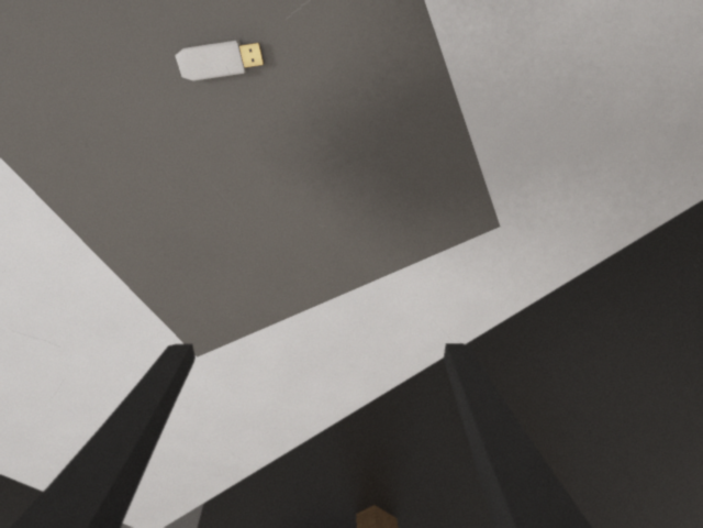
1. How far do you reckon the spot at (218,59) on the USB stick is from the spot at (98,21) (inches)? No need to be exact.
3 inches
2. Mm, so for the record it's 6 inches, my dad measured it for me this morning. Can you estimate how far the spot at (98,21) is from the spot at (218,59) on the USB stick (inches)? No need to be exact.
6 inches
